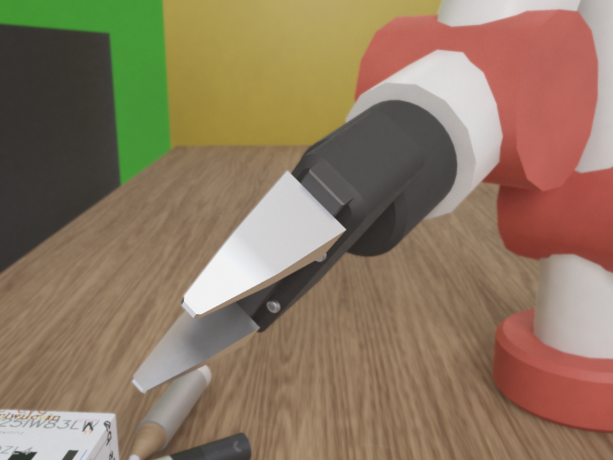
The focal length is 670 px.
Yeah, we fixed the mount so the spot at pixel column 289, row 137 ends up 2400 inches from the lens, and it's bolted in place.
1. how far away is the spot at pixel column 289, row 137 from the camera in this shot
I think there's been a mix-up: it looks like 56.9 inches, not 2400 inches.
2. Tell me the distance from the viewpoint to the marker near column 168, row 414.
It's roughly 13.8 inches from the lens.
